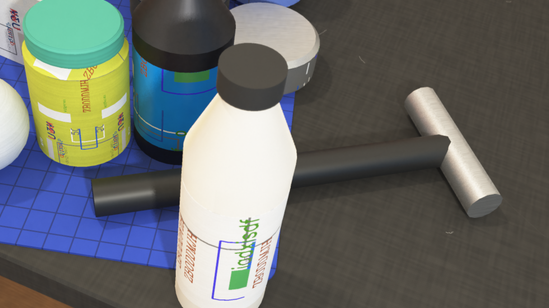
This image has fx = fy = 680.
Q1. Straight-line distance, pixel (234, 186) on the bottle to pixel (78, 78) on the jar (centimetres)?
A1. 14.8

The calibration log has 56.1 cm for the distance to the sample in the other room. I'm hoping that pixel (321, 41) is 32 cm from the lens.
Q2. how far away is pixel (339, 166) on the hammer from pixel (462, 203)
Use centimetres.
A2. 9.3

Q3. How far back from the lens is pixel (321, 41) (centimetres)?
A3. 60.1

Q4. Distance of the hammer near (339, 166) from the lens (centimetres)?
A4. 46.9

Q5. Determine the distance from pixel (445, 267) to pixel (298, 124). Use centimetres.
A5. 15.6

